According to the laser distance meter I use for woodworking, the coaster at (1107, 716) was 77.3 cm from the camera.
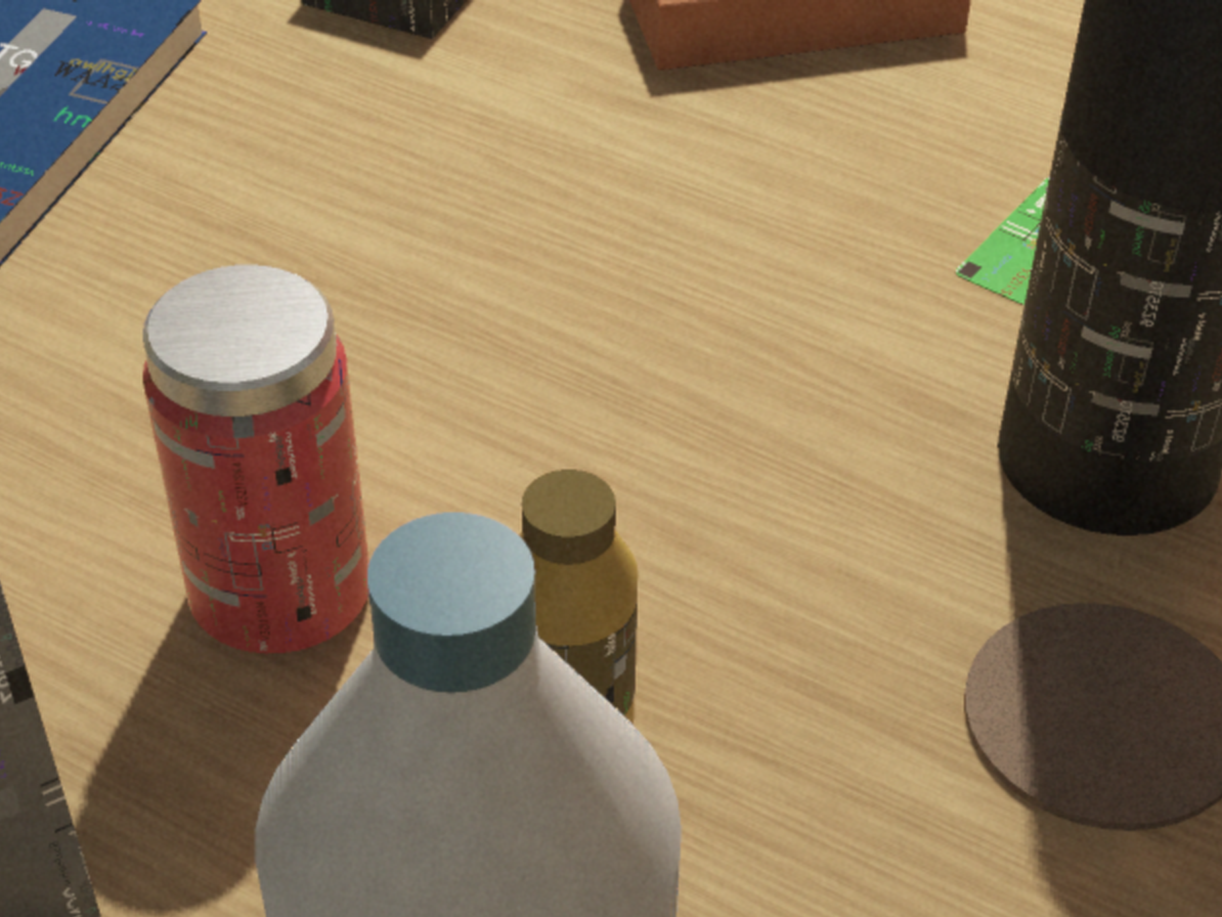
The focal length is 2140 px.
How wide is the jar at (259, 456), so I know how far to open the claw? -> 6.7 cm wide.
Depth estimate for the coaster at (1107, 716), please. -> That's given as 77.3 cm.
